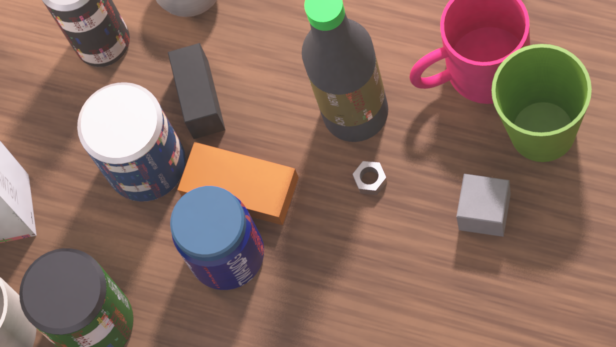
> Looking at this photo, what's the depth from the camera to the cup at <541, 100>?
1.62 m
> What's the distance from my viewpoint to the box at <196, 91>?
1.63 m
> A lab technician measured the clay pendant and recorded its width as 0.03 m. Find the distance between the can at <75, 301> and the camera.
1.51 m
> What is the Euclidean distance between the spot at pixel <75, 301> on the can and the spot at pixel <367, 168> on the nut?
0.29 m
